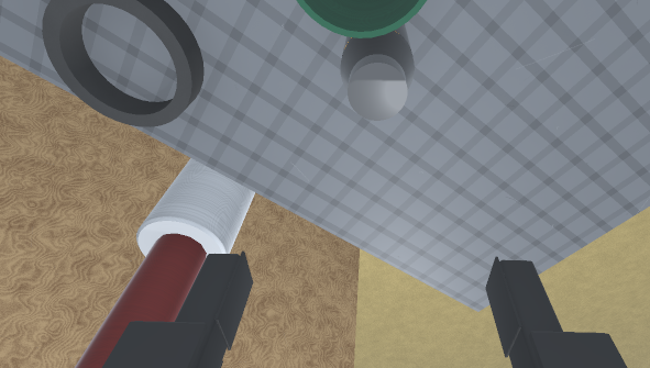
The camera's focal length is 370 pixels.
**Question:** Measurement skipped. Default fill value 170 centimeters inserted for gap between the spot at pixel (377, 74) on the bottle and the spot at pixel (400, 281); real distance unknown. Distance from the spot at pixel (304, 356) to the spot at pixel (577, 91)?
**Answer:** 54.4 centimeters.

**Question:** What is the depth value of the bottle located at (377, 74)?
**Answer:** 17.9 centimeters.

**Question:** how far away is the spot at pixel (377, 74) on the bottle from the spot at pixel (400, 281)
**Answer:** 175.6 centimeters.

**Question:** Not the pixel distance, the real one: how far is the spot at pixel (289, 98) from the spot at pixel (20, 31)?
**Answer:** 19.6 centimeters.

